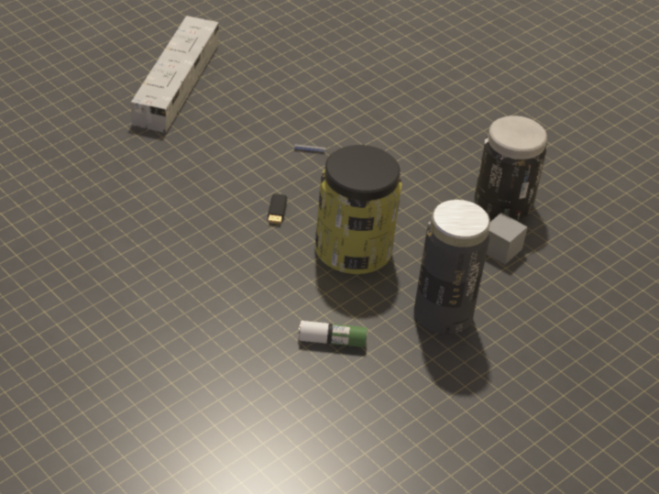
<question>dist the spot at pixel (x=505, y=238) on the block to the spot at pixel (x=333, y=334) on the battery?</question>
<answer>0.24 m</answer>
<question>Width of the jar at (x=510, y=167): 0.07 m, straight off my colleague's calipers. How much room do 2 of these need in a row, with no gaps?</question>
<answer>0.14 m</answer>
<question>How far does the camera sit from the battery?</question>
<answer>1.45 m</answer>
